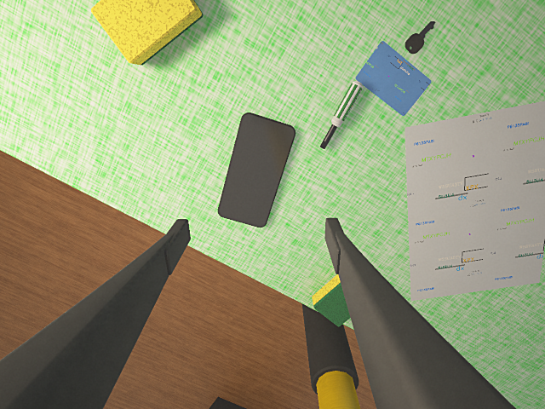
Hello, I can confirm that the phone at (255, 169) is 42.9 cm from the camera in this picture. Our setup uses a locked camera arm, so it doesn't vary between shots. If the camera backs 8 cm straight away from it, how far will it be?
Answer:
50.9 cm
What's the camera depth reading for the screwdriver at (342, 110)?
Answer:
39.1 cm
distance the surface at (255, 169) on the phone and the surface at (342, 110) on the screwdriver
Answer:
14.2 cm
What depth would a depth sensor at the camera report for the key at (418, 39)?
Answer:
37.2 cm
